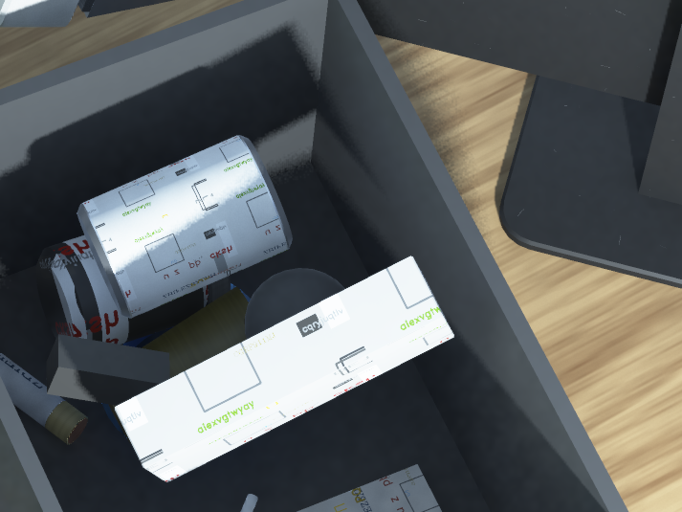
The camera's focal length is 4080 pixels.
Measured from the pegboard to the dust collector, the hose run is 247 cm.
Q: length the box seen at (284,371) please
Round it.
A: 19 cm.
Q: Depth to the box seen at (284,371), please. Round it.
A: 229 cm.
